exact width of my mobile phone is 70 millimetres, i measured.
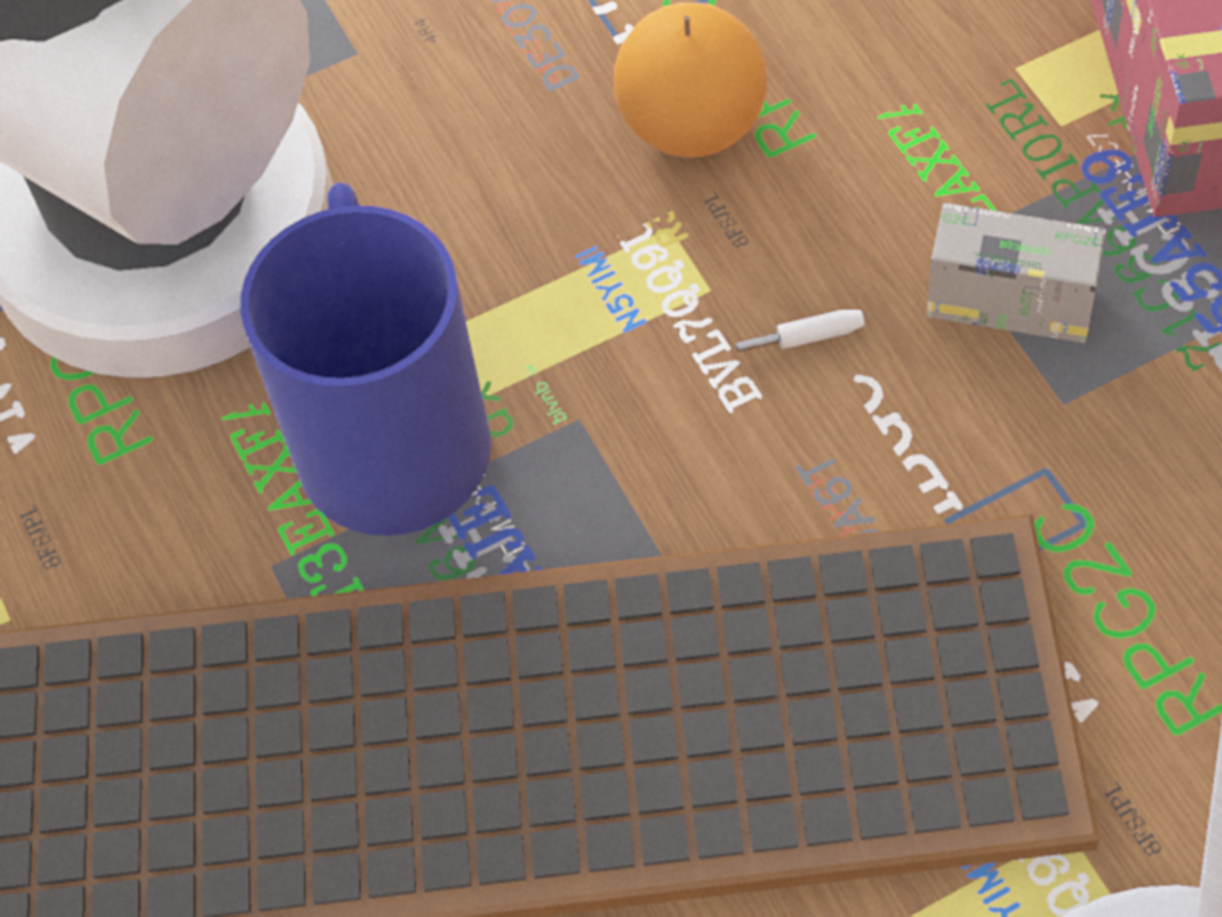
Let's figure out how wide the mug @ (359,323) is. approximately 74 millimetres
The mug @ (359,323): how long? approximately 129 millimetres
